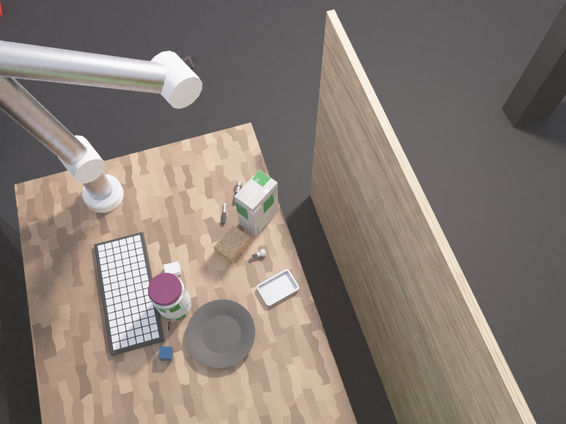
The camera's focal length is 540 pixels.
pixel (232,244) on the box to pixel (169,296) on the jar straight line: 0.8 ft
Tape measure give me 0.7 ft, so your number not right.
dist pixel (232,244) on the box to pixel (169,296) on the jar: 0.7 ft
